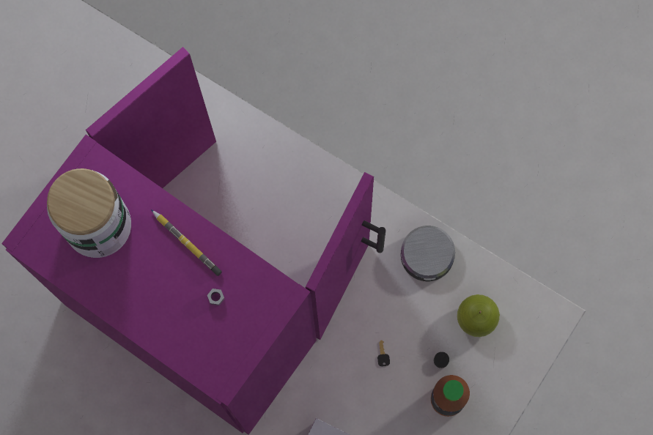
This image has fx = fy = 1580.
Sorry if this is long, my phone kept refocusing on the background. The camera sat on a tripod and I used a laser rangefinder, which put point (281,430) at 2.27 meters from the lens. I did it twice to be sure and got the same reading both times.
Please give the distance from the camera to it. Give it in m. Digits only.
2.27
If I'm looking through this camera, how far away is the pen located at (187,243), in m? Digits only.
1.9
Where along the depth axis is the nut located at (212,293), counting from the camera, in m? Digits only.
1.88
